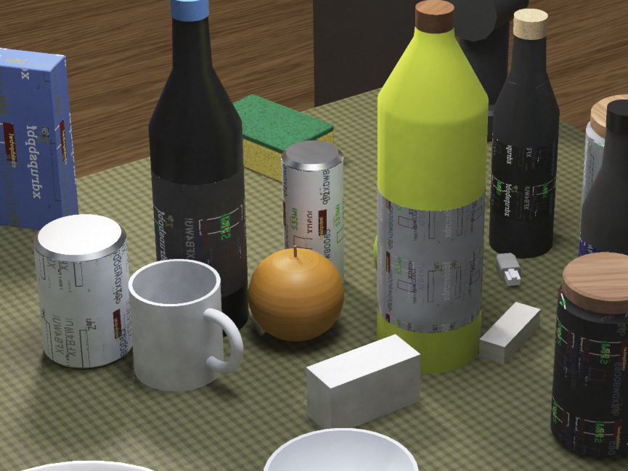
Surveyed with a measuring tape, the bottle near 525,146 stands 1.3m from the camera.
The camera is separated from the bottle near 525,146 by 1.3m.
